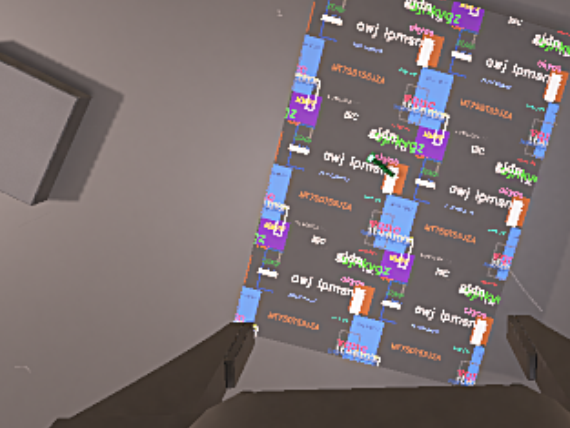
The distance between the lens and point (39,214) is 49.9 cm.
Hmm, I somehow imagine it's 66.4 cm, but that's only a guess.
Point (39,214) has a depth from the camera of 49.9 cm.
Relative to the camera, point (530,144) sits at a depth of 41.6 cm.
